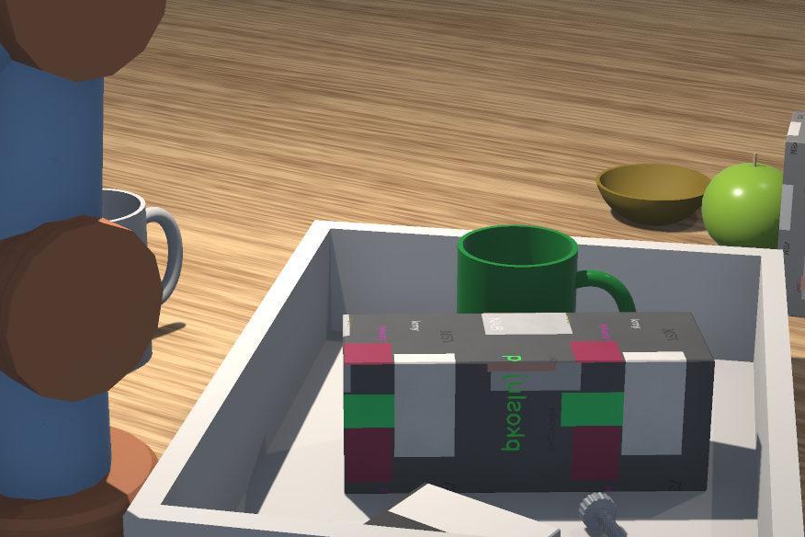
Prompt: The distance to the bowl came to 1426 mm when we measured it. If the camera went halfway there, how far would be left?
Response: 713 mm

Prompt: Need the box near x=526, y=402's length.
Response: 196 mm

